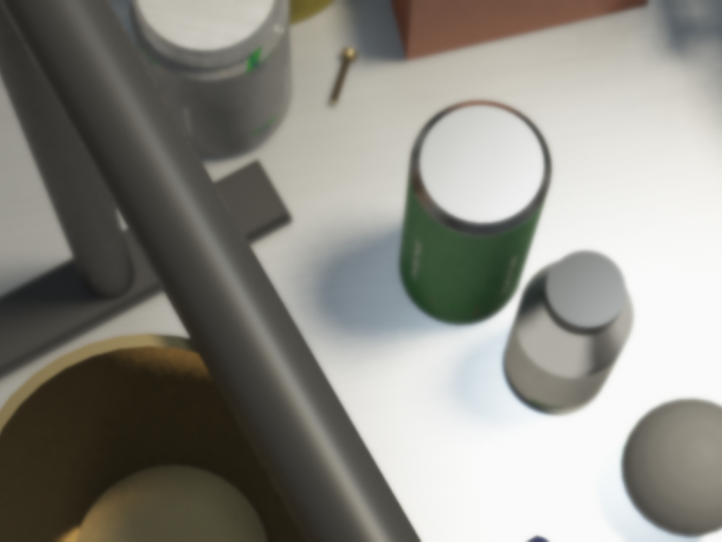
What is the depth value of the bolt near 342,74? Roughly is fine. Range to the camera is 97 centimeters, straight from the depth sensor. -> It's 97 centimeters away.
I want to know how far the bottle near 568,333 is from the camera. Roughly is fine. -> 83 centimeters from the camera.
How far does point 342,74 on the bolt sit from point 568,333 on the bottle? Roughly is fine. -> It comes to 20 centimeters.
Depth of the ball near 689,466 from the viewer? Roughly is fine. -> That's 87 centimeters.
